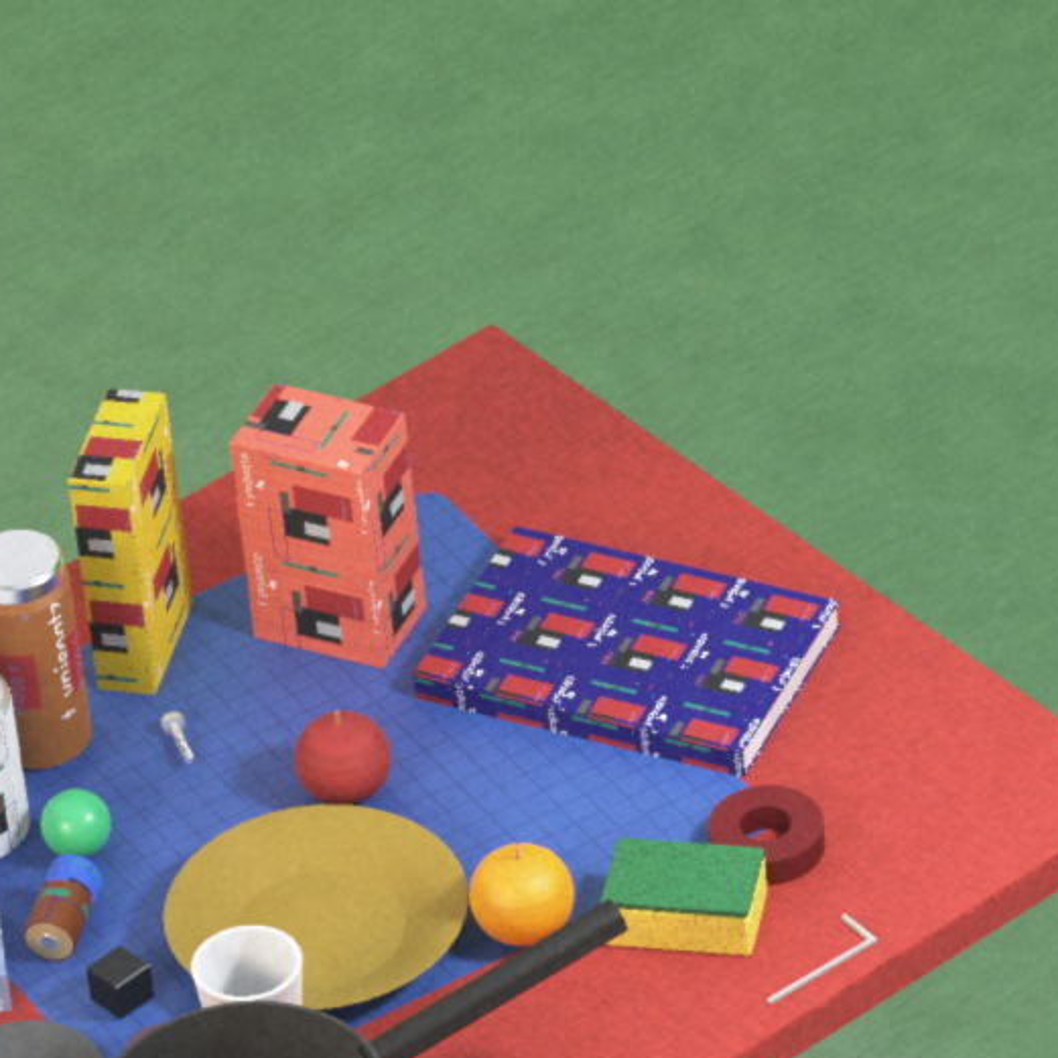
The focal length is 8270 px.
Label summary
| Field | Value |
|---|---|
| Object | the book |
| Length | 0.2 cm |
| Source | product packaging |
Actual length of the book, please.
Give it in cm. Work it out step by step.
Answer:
0.2 cm can't be right, so I'll go by the picture.
Distance ≈ 516.6 cm
Opposite edges: (458, 611), (798, 691)
Size in the image = √((798 − 458)² + (691 − 611)²) = 349 px
Physical size = distance × size in the image ÷ focal length = 516.6 × 349 ÷ 8270 = 21.8 cm
